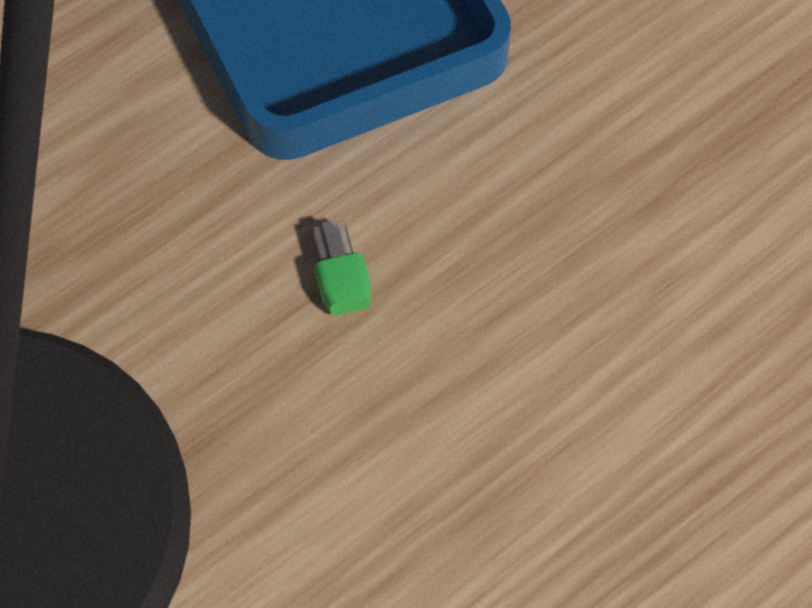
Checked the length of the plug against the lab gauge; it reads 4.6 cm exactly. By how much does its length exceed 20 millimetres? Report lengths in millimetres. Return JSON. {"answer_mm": 26}
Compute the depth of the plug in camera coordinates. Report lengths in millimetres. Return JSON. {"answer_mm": 1094}
